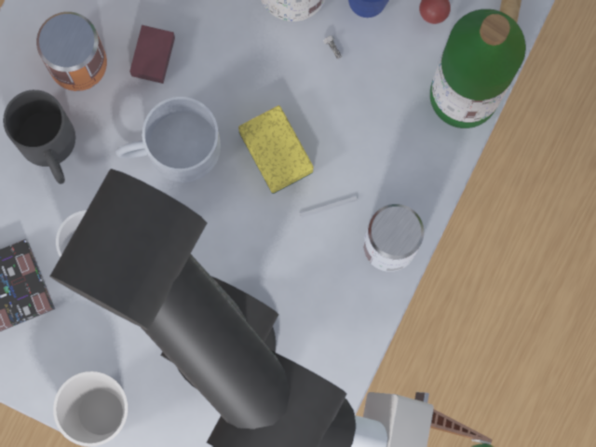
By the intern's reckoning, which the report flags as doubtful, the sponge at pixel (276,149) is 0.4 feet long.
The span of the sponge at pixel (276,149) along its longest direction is 0.3 feet.
